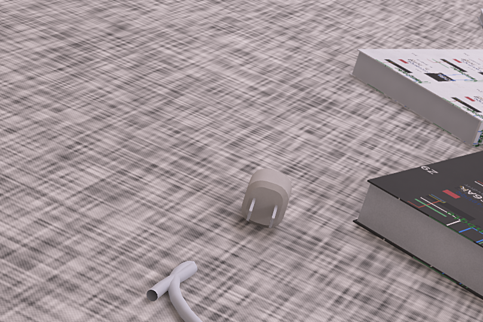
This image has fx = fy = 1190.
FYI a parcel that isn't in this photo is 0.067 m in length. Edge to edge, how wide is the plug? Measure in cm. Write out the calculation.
Depth ~ 65.2 cm
Edges: (246, 191), (286, 205)
Apparent size = sqrt((286 - 246)**2 + (205 - 191)**2) = 42 px
Actual size = depth * apparent size / focal length = 65.2 * 42 / 1190 = 2.3 cm
